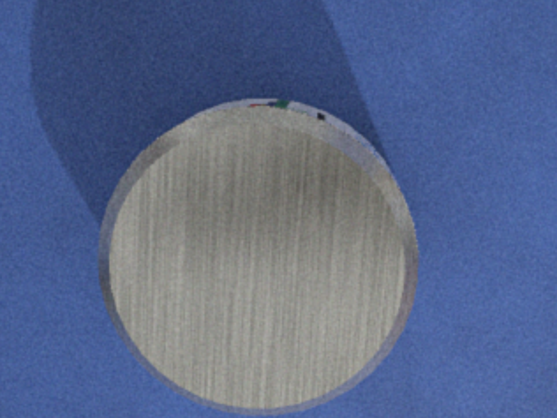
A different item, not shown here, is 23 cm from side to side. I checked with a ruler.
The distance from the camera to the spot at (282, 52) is 25 cm.
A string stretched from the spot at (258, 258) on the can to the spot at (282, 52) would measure 6 cm.
